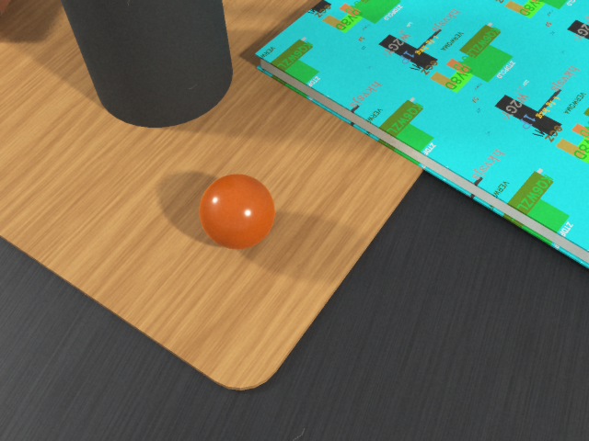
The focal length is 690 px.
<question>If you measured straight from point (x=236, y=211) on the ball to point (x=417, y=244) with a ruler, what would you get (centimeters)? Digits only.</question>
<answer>7.9</answer>
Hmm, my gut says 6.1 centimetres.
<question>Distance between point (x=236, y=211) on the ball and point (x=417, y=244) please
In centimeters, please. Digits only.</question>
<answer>7.9</answer>
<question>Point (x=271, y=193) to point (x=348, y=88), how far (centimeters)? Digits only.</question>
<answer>6.4</answer>
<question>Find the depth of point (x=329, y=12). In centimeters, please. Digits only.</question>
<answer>35.6</answer>
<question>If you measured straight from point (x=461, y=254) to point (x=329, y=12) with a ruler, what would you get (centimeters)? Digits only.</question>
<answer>14.8</answer>
